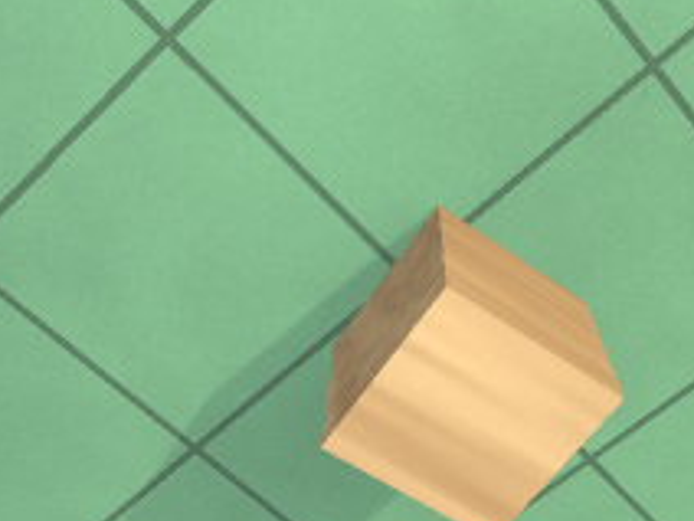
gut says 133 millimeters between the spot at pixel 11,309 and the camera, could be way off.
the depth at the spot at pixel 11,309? 143 millimeters
